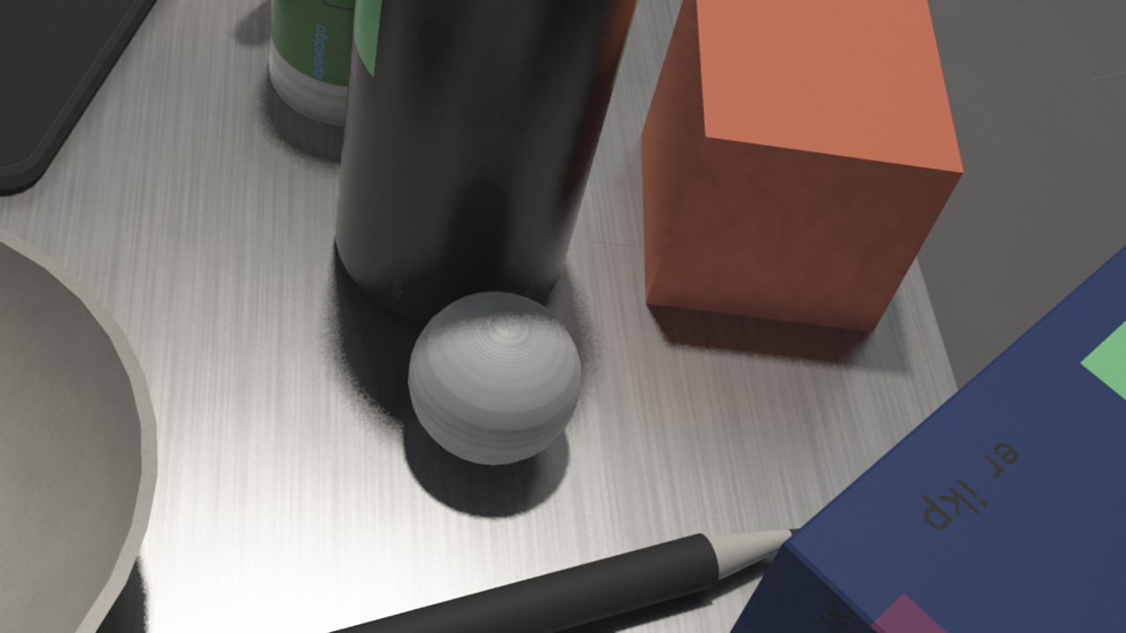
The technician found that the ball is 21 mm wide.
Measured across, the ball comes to 21 mm.
